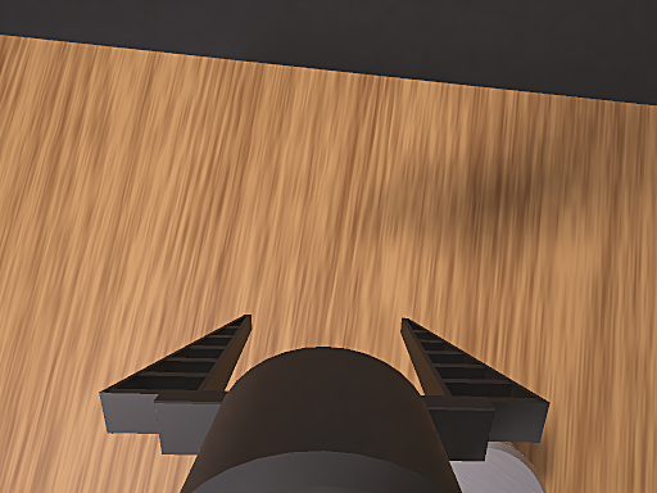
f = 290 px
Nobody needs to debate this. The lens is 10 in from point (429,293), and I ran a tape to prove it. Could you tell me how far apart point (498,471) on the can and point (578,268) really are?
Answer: Around 7 in.
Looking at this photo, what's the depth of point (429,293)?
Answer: 10 in.
